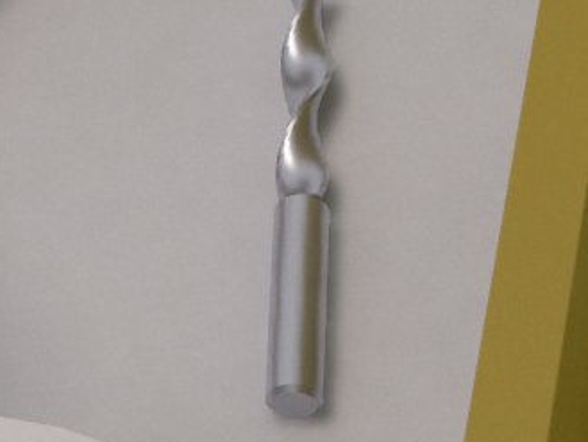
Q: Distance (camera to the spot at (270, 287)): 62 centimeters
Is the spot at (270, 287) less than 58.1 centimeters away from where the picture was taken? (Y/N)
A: N
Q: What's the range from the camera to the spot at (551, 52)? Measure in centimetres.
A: approximately 33.6 centimeters
